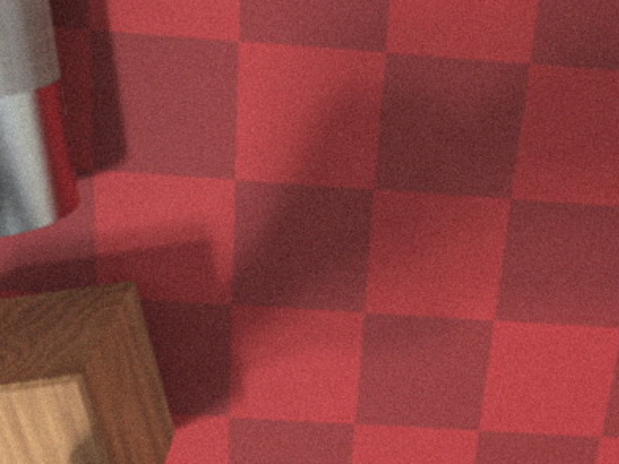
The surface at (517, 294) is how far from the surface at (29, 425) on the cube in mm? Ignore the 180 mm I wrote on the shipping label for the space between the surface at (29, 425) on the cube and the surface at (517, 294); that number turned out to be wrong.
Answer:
around 94 mm
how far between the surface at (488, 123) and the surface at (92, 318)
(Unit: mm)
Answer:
around 82 mm
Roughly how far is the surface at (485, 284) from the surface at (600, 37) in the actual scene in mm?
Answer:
around 54 mm
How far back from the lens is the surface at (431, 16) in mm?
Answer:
around 158 mm
